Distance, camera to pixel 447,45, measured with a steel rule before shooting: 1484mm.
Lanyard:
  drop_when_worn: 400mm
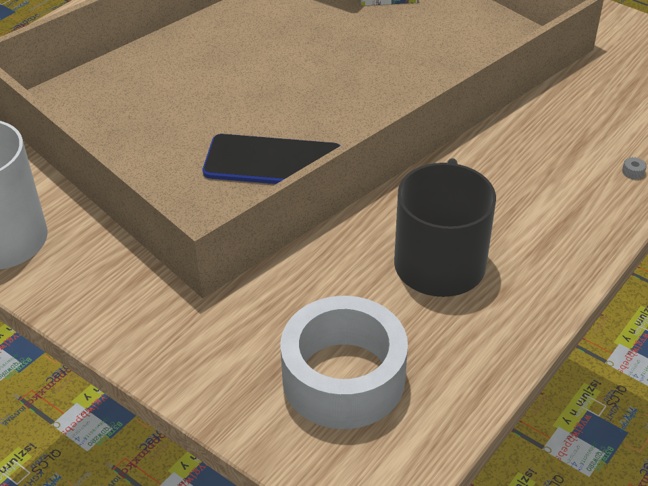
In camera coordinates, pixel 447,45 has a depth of 1484mm.
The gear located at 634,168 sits 1272mm from the camera.
